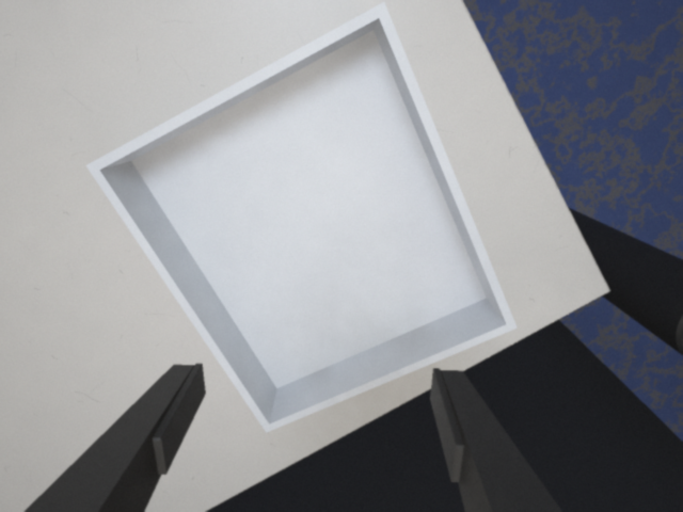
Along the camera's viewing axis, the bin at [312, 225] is 43.2 cm out.
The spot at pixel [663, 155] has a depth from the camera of 125.9 cm.
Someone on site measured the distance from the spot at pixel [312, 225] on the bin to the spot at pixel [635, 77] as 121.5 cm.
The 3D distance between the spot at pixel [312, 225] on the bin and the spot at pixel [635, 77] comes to 121.5 cm.
